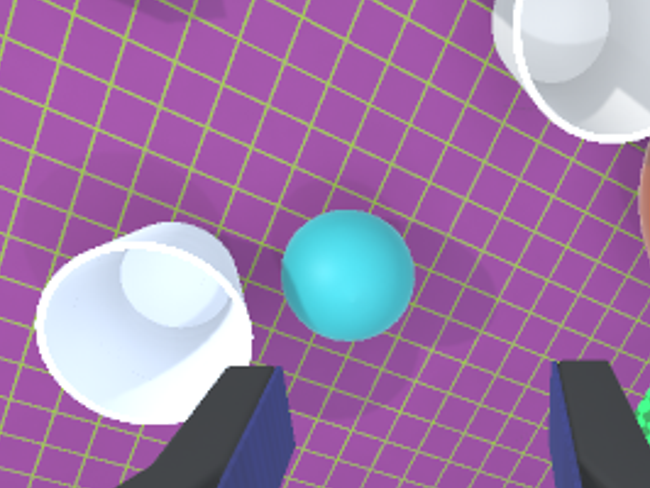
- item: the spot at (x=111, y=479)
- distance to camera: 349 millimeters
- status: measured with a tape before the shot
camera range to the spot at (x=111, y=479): 349 millimeters
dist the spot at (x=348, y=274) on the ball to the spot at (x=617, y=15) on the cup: 149 millimeters
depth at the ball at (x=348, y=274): 268 millimeters
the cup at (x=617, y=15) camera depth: 283 millimeters
